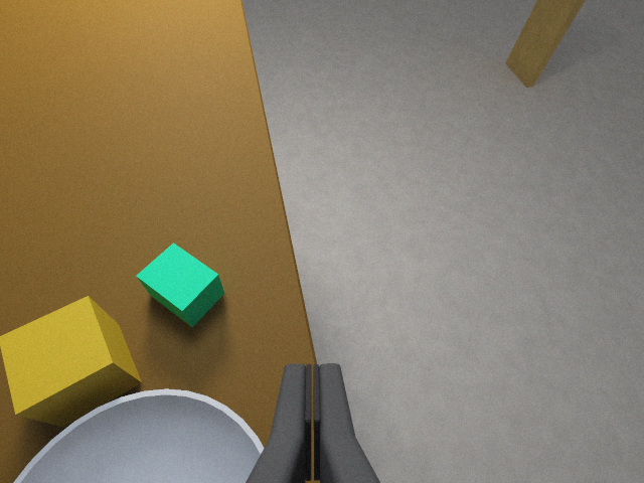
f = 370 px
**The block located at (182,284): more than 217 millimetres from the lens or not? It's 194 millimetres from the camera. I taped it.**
No

